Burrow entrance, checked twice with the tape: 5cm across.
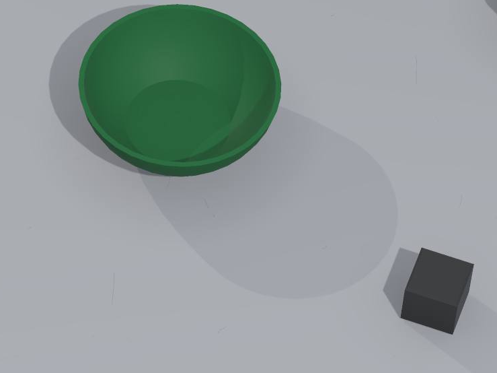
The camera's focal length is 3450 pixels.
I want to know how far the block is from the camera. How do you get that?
Actual size ~ 3.2 cm
Edge pixels: (408, 281), (465, 300)
Size in pixels = sqrt((465 - 408)**2 + (300 - 281)**2) = 60 px
Distance = focal length * actual size / size in pixels = 3450 * 3.2 / 60 = 184.0 cm
